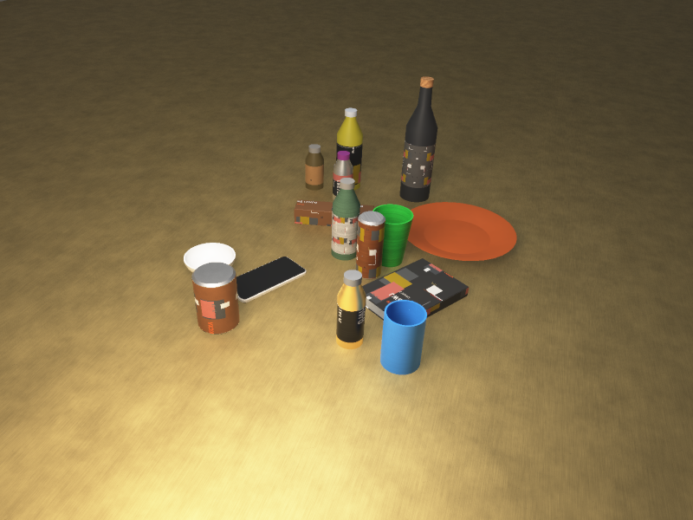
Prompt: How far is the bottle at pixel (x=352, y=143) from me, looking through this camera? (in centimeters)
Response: 144.5 centimetres

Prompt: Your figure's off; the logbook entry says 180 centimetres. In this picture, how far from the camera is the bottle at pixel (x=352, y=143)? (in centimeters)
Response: 180 centimetres

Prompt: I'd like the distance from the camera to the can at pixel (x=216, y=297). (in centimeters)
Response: 122.2 centimetres

